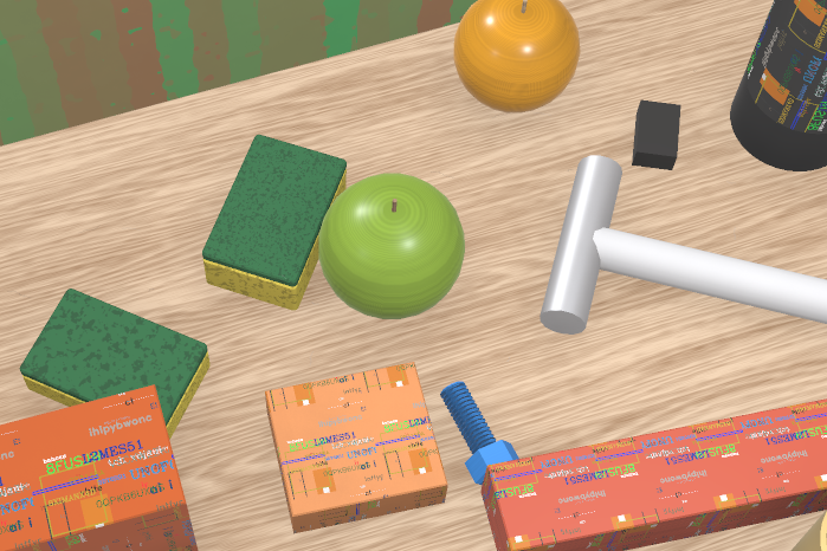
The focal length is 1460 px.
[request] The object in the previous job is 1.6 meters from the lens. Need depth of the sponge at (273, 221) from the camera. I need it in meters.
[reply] 0.849 meters
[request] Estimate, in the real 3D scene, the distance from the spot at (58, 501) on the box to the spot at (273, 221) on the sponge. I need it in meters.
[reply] 0.223 meters
